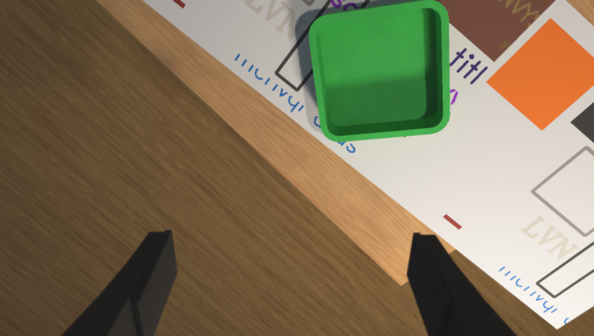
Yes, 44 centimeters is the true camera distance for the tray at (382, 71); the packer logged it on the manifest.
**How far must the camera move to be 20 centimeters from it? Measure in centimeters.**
24 centimeters

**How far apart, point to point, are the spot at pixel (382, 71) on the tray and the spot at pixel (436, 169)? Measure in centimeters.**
approximately 12.8 centimeters

